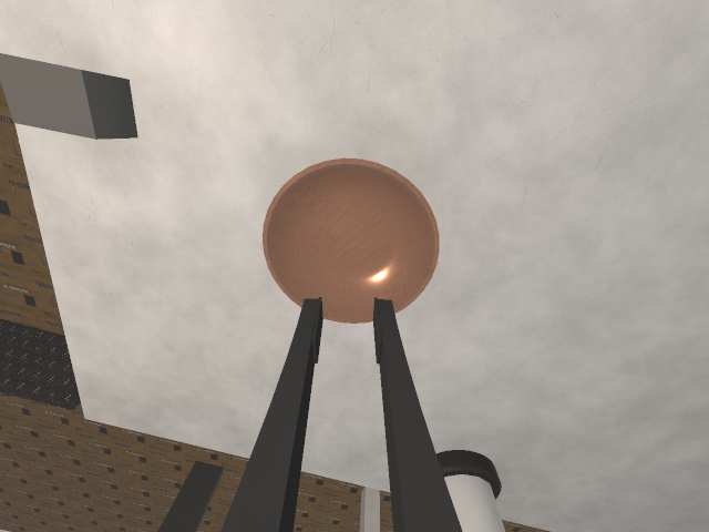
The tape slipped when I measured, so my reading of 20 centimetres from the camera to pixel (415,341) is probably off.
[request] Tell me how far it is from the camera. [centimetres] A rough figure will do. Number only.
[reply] 25
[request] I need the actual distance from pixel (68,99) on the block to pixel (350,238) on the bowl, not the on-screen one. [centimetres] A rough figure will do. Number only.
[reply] 18
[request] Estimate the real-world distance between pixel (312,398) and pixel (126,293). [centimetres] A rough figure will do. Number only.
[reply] 20
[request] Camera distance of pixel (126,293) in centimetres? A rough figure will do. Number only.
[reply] 25
